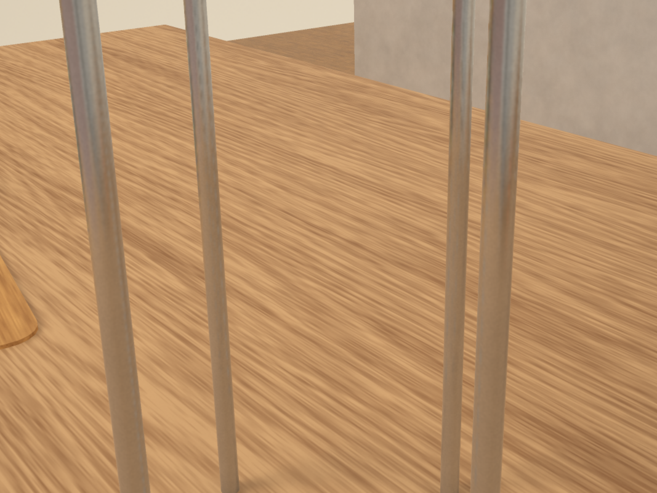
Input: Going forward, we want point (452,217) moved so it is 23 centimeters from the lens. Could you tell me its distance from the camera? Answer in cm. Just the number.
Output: 31.3
